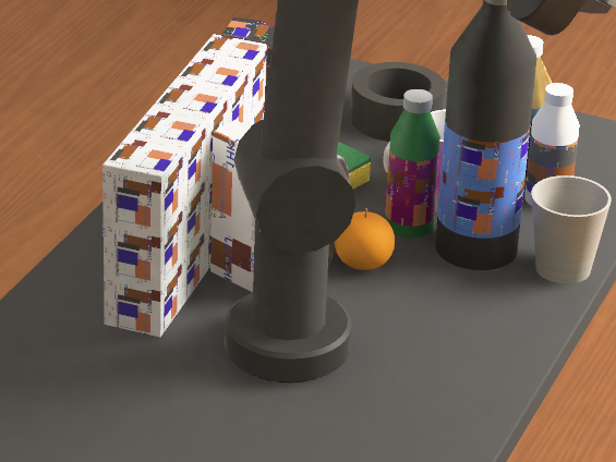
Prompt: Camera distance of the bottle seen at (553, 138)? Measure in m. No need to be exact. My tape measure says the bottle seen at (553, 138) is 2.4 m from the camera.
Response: 2.4

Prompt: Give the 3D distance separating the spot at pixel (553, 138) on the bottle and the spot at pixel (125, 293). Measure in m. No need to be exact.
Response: 0.5

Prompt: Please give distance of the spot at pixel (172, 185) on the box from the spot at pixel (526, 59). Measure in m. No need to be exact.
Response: 0.4

